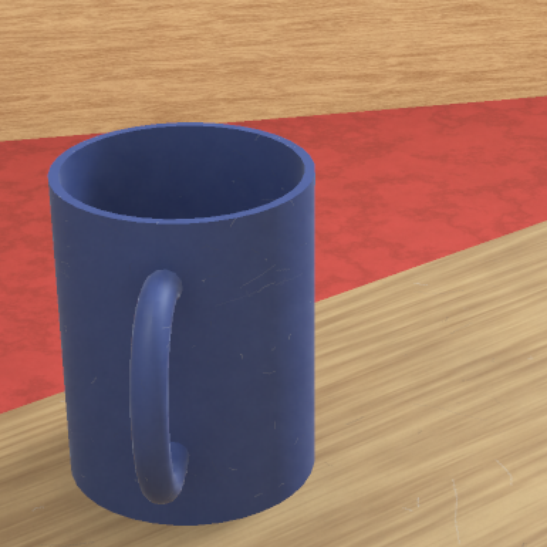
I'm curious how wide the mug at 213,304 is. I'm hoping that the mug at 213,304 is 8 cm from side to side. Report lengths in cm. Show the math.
Distance from the camera ≈ 48.8 cm
Edges: (60, 323), (314, 323)
Apparent size = 314 − 60 = 254 px
Focal length ≈ 1680 px
True size = distance from the camera × apparent size / focal length = 48.8 × 254 / 1680 = 7.4 cm
